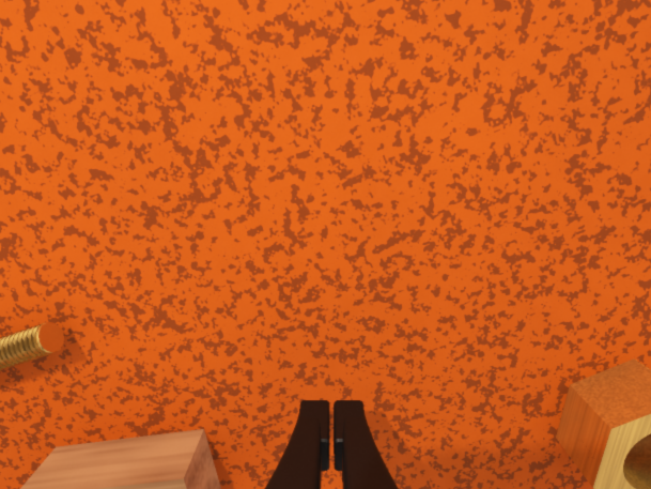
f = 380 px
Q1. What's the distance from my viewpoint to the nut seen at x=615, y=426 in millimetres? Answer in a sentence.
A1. The nut seen at x=615, y=426 is at a depth of 112 mm.

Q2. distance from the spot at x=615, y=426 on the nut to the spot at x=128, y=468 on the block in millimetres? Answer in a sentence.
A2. The distance from the spot at x=615, y=426 on the nut to the spot at x=128, y=468 on the block is 150 mm.

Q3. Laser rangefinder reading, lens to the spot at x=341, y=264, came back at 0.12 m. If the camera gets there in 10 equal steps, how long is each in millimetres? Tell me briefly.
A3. Going by the figure you gave, it's 12 mm.

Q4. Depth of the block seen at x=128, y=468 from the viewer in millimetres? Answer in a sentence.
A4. The camera sees the block seen at x=128, y=468 at a depth of 126 mm.

